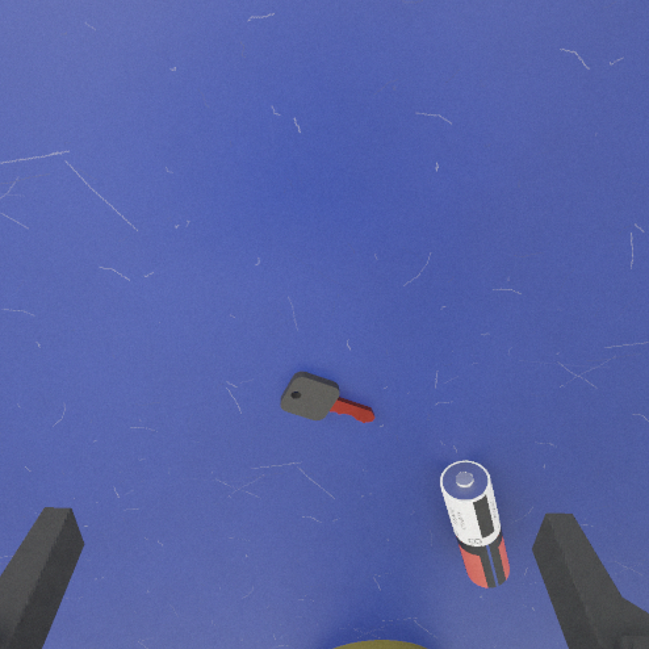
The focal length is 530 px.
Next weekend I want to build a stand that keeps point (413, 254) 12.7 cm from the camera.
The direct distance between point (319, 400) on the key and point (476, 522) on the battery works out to 8.8 cm.
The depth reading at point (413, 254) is 17.7 cm.
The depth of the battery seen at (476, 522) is 23 cm.
